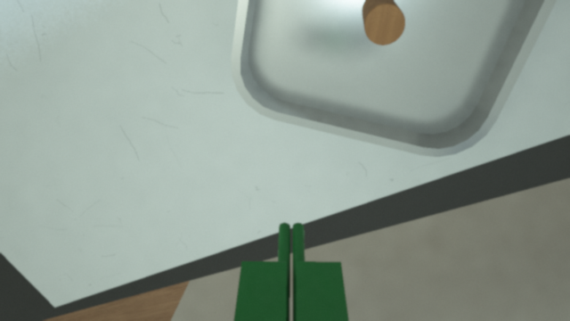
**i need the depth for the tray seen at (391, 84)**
29.2 cm

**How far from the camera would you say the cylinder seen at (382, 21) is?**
21.9 cm

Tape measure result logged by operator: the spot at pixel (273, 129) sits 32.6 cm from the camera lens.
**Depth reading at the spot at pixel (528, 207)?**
75.5 cm

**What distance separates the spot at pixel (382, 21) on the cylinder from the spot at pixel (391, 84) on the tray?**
8 cm

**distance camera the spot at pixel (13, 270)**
46.1 cm

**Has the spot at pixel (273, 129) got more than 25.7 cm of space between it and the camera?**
yes

